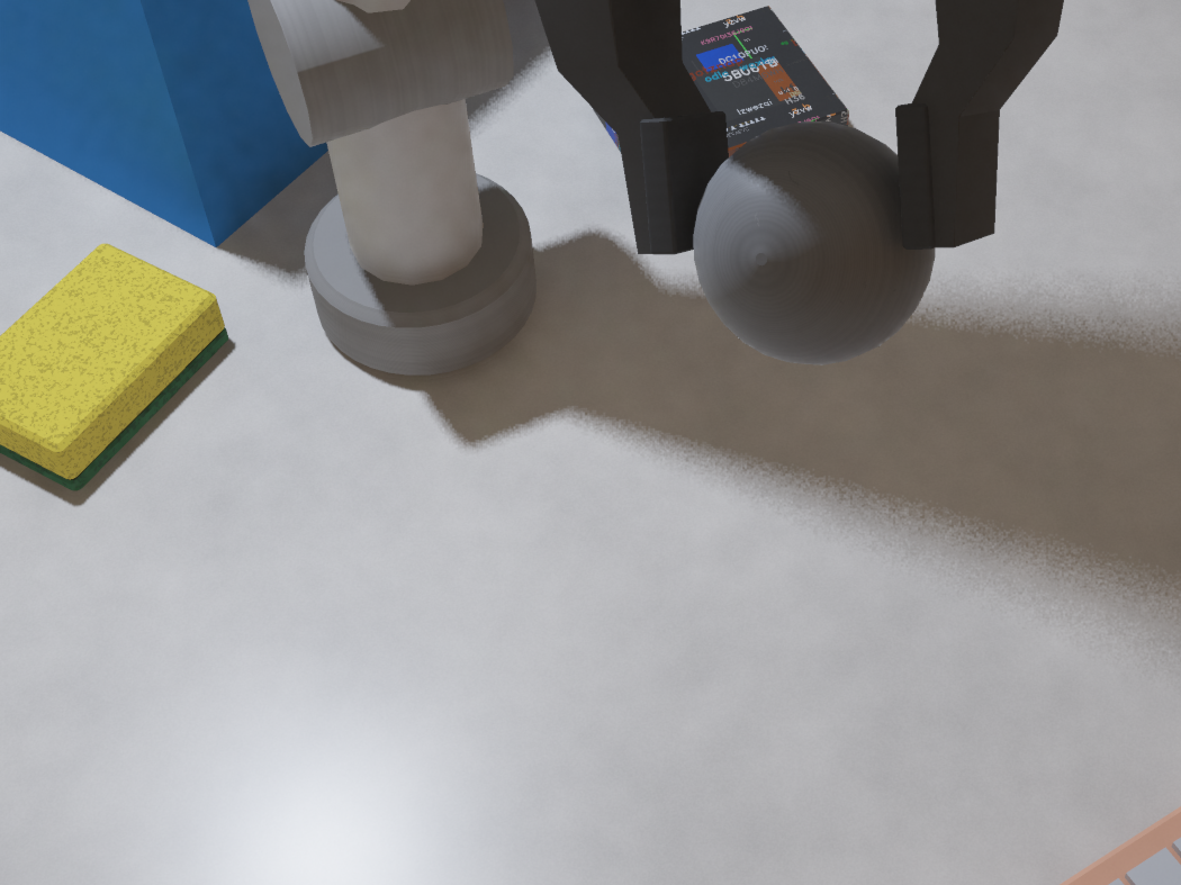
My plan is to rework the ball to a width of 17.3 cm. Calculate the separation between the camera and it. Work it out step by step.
Real span ≈ 3.7 cm
Opposite edges: (701, 288), (899, 207)
Span in pixels = √((899 − 701)² + (288 − 207)²) = 214 px
Focal length ≈ 1860 px
Depth = focal length × real span / span in pixels = 1860 × 3.7 / 214 = 32.2 cm
